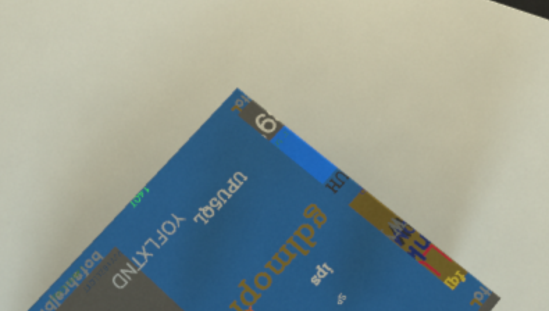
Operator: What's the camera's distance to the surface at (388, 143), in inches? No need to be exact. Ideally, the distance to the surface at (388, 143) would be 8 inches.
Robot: approximately 9 inches
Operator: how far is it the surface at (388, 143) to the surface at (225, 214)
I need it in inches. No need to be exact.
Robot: approximately 4 inches
